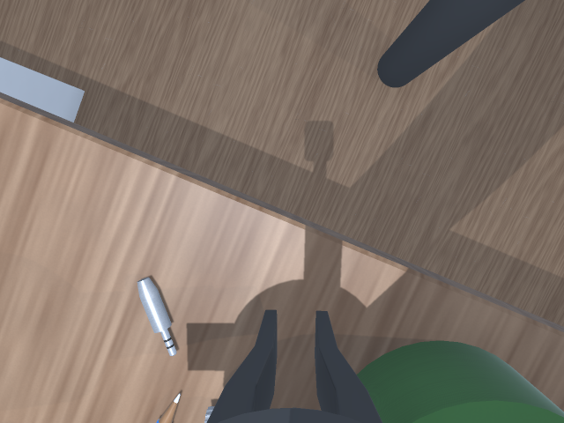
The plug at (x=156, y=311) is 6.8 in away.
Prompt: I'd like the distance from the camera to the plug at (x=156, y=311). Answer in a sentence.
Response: The answer is 6.8 in.

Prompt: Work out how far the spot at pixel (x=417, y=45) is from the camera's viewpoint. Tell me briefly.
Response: Depth: 25.6 in.

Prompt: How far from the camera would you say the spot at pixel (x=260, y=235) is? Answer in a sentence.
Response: That's 7 in.

